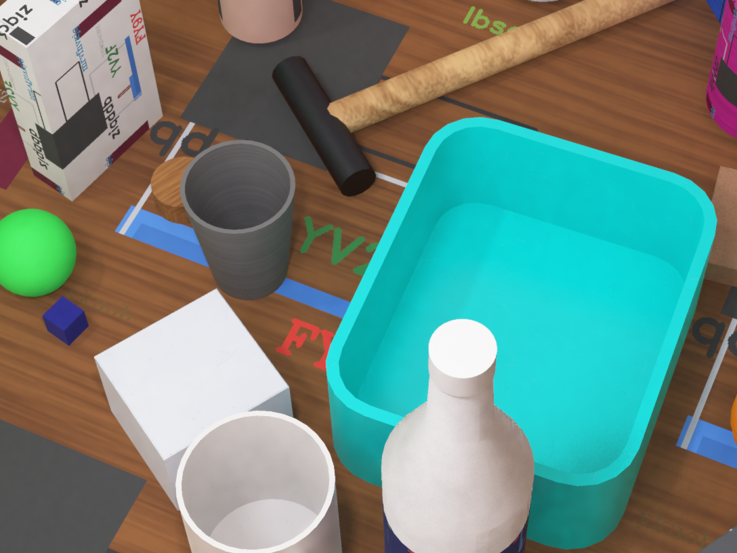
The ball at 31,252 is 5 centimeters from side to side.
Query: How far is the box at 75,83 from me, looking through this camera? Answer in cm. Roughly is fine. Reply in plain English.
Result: In camera coordinates, the box at 75,83 has a depth of 99 centimeters.
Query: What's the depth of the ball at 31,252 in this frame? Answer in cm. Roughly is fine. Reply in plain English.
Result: The camera sees the ball at 31,252 at a depth of 98 centimeters.
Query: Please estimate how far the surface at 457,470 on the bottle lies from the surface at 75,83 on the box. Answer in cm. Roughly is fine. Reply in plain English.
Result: The vector from the surface at 457,470 on the bottle to the surface at 75,83 on the box has a length of 39 centimeters.
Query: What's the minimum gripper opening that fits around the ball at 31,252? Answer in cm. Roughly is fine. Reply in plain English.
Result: For the ball at 31,252, the width is 5 centimeters.
